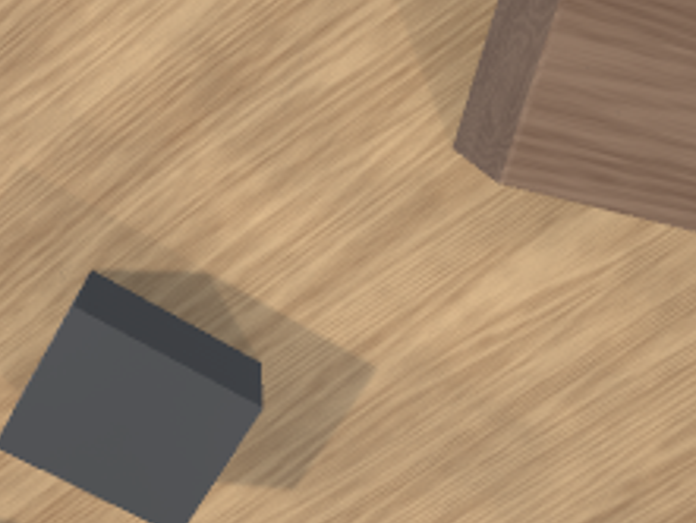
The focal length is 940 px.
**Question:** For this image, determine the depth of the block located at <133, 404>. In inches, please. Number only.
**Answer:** 10.4

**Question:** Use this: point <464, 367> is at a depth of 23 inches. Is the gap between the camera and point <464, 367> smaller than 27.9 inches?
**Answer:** Yes

